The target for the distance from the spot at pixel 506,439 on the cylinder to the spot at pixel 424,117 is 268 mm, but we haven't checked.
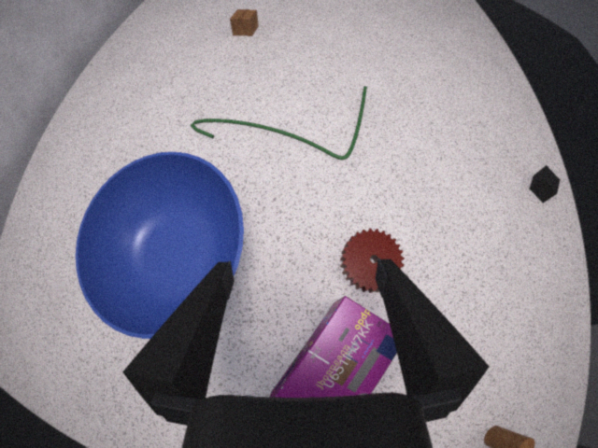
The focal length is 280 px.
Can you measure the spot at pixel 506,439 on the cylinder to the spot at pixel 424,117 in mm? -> Estimated: 349 mm.
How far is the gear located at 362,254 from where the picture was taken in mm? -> I'd say 226 mm.
